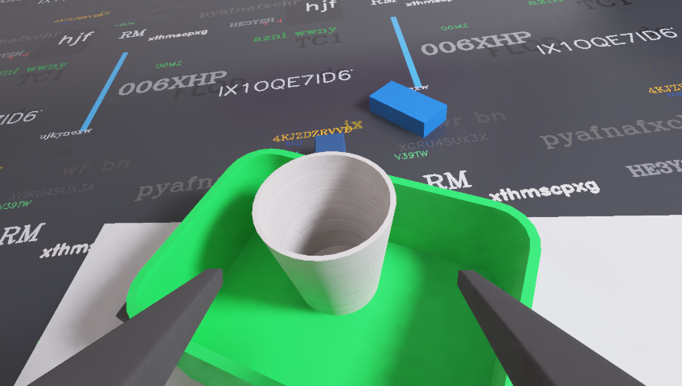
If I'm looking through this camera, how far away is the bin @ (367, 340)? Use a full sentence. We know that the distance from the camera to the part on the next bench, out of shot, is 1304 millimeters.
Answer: The z-distance from the camera to the bin @ (367, 340) is 268 millimeters.
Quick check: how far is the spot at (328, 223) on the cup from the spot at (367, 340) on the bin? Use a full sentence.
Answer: Taking depth into account, the spot at (328, 223) on the cup and the spot at (367, 340) on the bin are 84 millimeters apart.
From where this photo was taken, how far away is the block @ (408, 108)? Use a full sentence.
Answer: The block @ (408, 108) is at a depth of 405 millimeters.
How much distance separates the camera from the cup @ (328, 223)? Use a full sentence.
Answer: The cup @ (328, 223) is at a depth of 301 millimeters.
